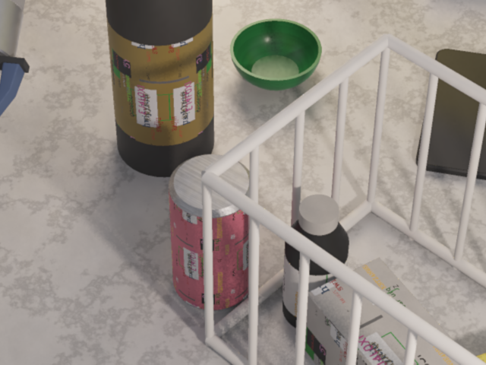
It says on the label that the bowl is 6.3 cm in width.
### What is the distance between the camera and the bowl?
The camera is 106.6 cm from the bowl.

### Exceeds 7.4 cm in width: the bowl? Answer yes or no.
No

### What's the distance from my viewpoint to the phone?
The depth is 101.6 cm.

